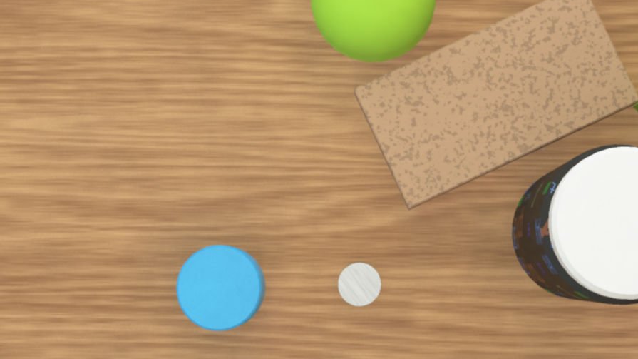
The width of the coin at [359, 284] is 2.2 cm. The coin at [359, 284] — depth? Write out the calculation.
Physical span = 2.2 cm (given)
Opposite edges: (338, 284), (381, 284)
Span in pixels = 381 − 338 = 43 px
Focal length ≈ 1410 px
Depth = focal length × physical span ÷ span in pixels = 1410 × 2.2 ÷ 43 = 72.1 cm
